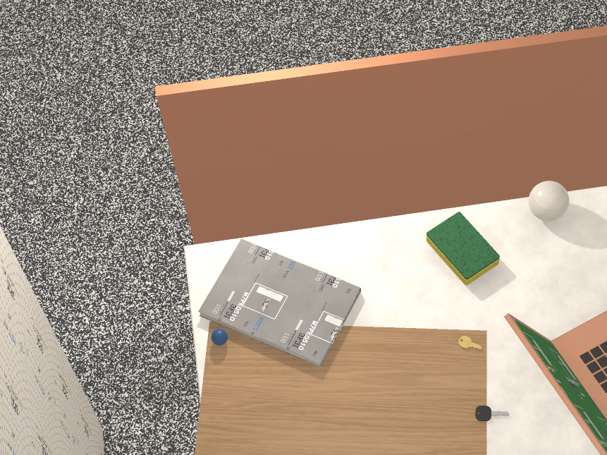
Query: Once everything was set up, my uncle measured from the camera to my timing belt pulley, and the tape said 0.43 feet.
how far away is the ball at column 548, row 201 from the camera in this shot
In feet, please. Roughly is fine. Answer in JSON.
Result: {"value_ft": 7}
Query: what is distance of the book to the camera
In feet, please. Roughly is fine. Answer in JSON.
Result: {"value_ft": 7}
